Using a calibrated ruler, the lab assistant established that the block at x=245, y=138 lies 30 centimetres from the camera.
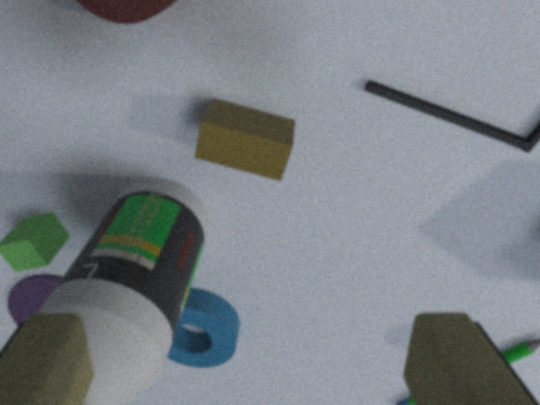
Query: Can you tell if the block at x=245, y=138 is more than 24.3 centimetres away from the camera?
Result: yes
